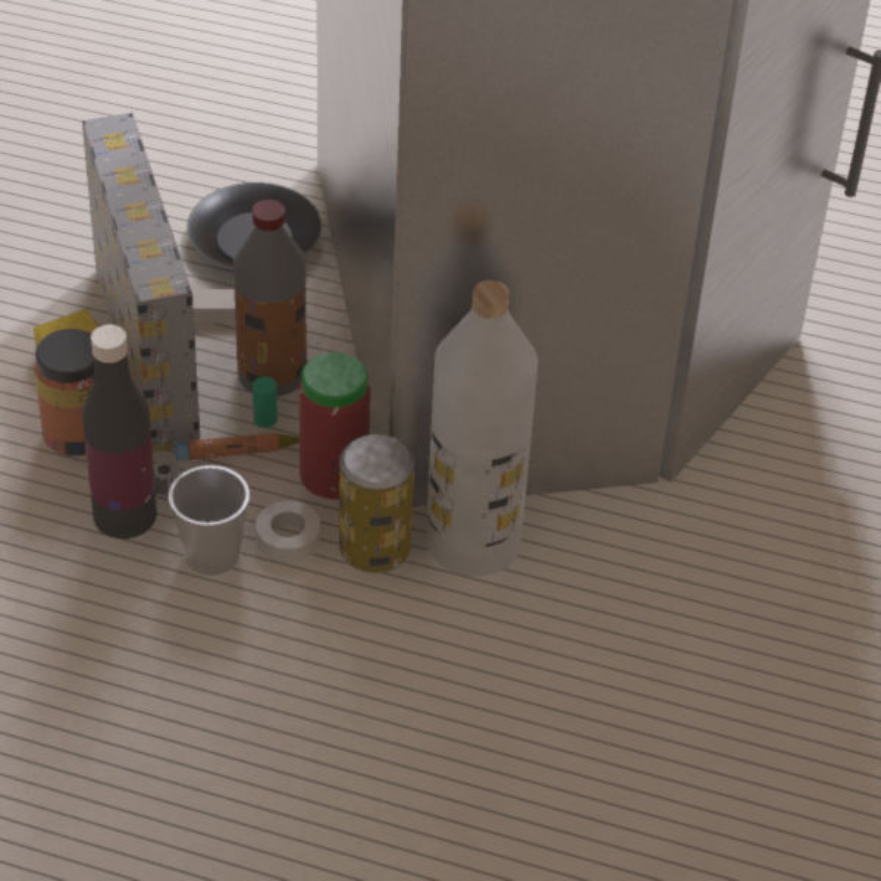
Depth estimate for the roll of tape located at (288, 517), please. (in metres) 2.14 m
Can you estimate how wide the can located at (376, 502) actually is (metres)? 0.06 m
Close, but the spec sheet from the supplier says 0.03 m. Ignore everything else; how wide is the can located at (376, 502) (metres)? 0.03 m
